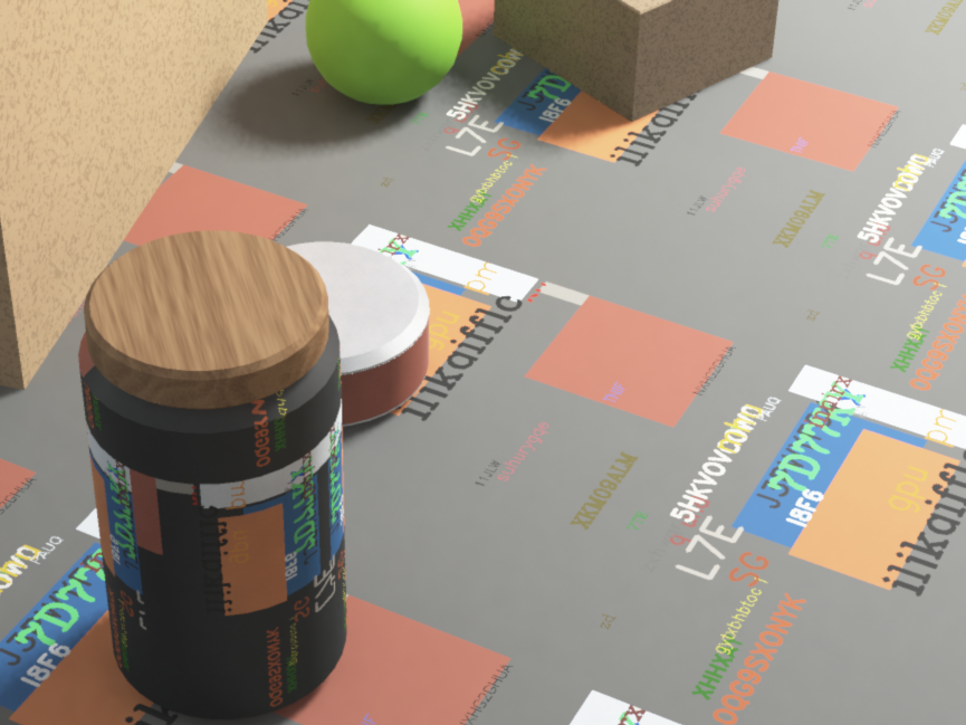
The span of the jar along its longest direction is 6.5 inches.
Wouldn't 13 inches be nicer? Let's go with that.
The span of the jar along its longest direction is 6.5 inches.
